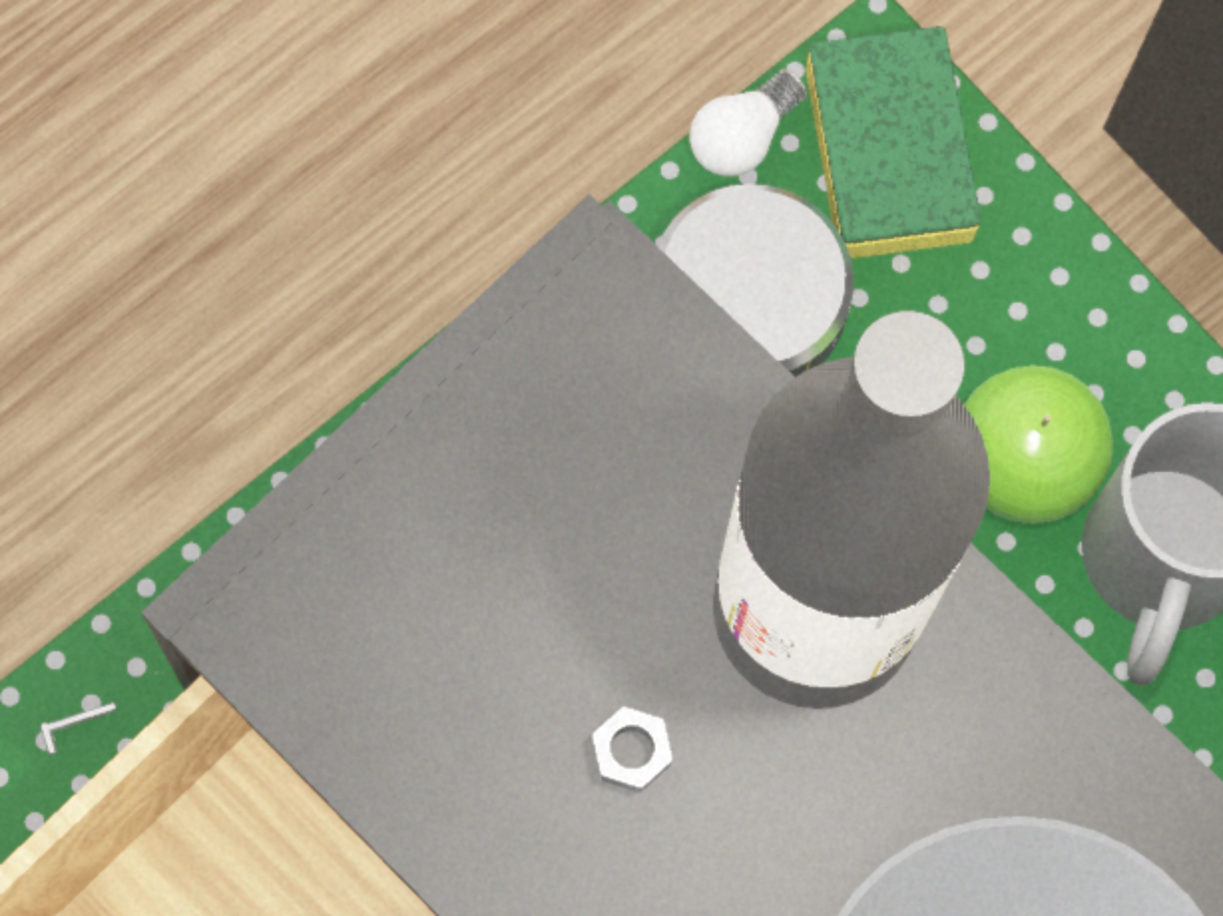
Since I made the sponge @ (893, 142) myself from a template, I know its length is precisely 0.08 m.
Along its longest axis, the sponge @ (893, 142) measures 0.08 m.
